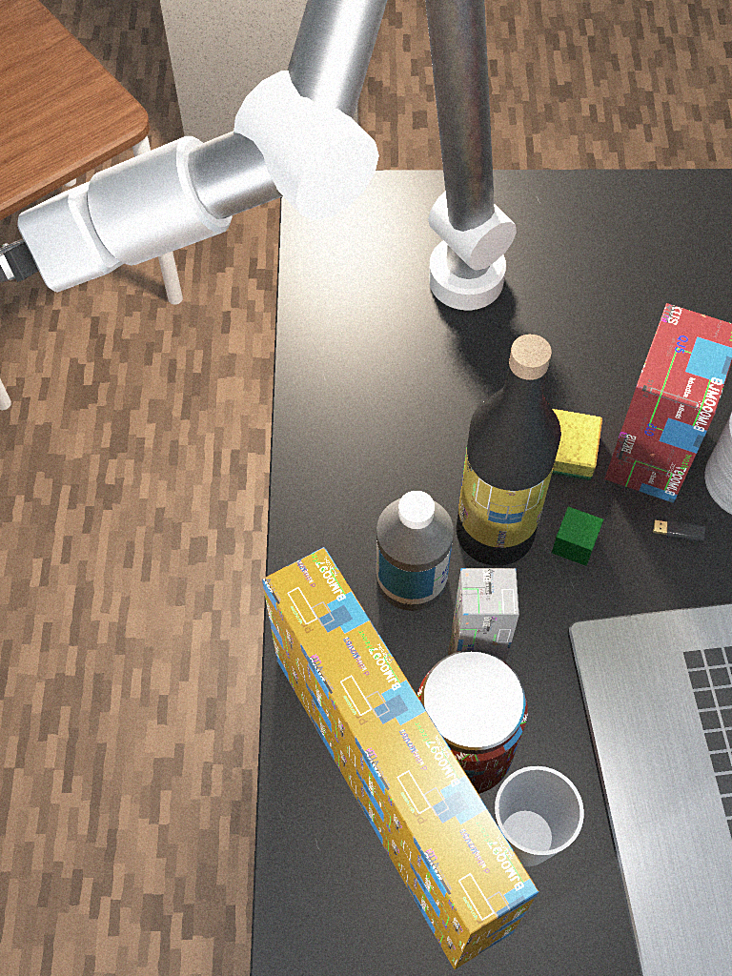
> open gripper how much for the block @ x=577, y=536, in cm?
Approx. 3.3 cm.
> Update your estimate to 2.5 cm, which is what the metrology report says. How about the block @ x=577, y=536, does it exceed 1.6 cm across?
Yes.
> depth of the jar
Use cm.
Approx. 72.8 cm.
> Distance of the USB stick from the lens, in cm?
Approx. 88.8 cm.
